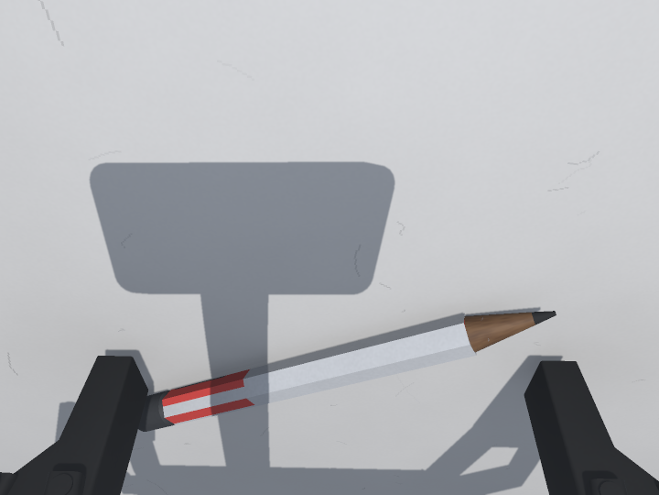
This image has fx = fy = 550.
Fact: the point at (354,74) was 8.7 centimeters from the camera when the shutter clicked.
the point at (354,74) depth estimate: 8.7 centimeters.
